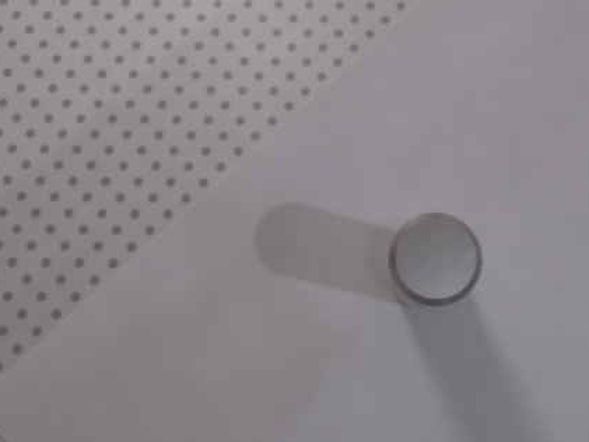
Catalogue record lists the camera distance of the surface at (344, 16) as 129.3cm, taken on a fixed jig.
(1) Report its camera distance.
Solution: 129.3cm
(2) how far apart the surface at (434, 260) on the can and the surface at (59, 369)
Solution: ~31.2cm
